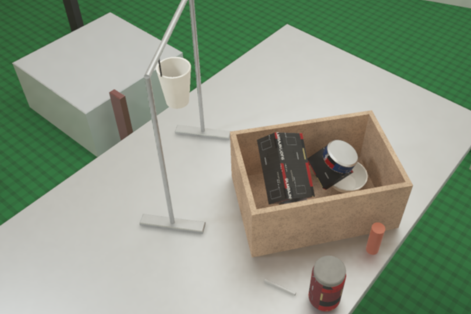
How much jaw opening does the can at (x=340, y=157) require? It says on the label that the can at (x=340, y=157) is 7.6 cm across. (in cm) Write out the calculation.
True span = 7.6 cm (from the question)
No estimate is needed, so the answer is 7.6 cm.
